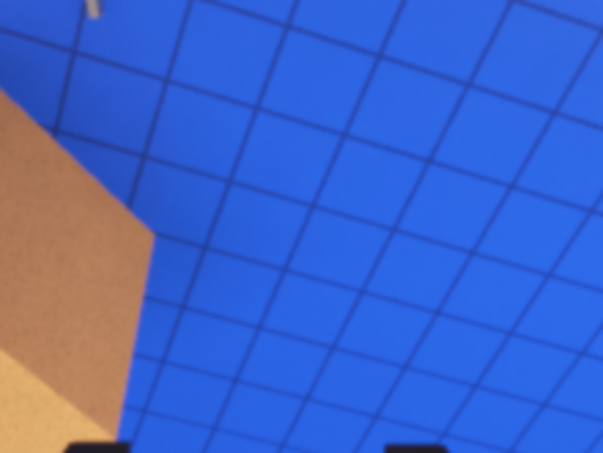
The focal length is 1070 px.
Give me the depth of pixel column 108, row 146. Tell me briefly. Depth: 0.296 m.
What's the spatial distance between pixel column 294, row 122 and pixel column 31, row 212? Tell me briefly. Estimated: 0.074 m.
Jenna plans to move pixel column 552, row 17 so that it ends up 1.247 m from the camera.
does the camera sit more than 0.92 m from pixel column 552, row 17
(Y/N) N
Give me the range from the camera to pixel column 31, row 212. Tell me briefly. That's 0.267 m.
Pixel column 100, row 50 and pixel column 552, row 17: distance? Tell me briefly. About 0.114 m apart.
